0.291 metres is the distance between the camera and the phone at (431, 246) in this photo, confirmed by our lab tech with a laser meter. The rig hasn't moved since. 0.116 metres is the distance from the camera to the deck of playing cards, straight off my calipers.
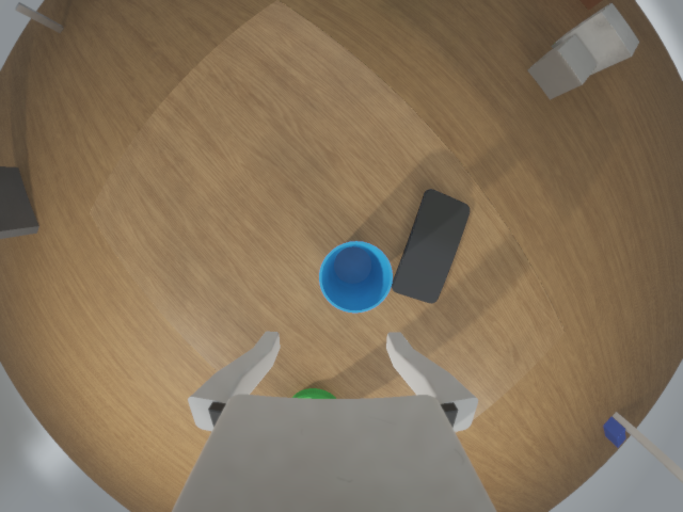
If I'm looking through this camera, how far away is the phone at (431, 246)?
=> 0.291 metres.
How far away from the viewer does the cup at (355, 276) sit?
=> It's 0.299 metres away.
